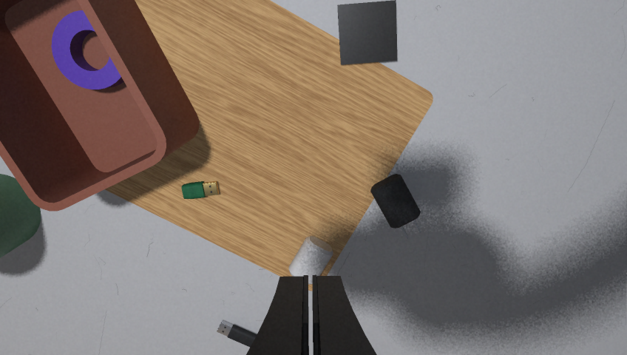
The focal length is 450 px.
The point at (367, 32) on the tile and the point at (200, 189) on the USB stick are 8 in apart.
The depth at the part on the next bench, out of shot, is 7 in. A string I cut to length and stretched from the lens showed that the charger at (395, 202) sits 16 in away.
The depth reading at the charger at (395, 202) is 16 in.
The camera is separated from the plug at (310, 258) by 16 in.
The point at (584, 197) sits 17 in from the camera.
